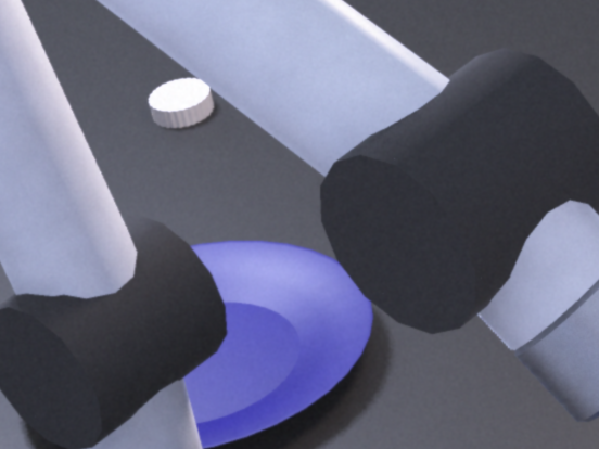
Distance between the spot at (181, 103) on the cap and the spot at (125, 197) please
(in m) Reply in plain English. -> I'd say 0.11 meters.
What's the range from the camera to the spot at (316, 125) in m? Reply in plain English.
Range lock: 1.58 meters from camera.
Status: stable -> That's given as 1.58 meters.
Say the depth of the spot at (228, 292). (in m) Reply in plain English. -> That's 2.29 meters.
